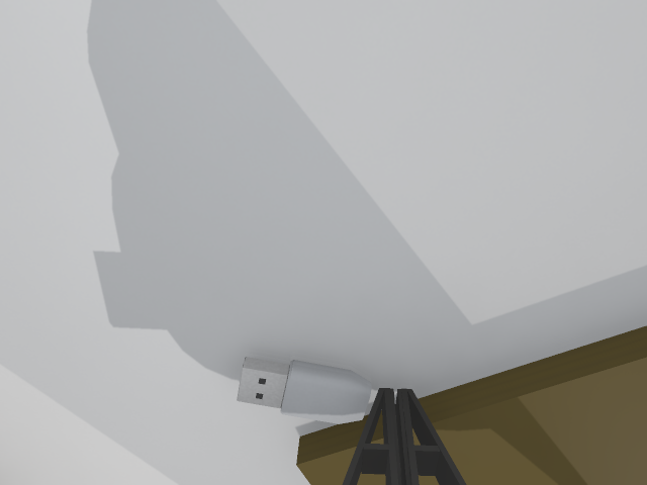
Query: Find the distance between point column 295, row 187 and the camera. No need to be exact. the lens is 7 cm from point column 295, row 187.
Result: 7 cm
